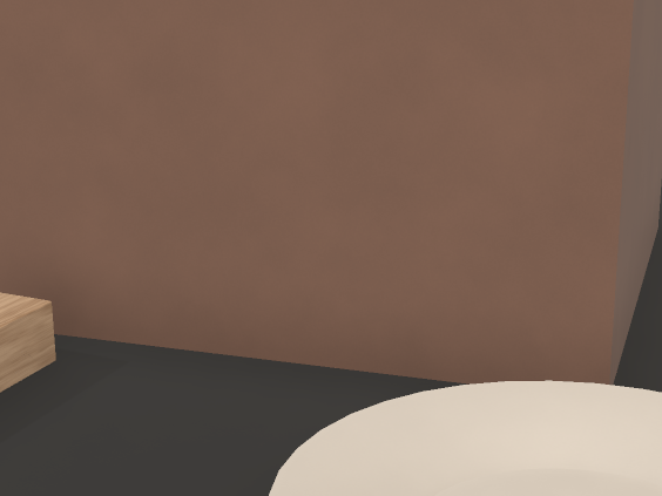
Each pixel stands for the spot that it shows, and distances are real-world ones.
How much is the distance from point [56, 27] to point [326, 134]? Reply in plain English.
It's about 12.9 centimetres.
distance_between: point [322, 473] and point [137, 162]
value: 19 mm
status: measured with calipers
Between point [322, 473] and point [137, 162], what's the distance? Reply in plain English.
That 19 mm doesn't fit this picture. I'd estimate 19 centimetres.
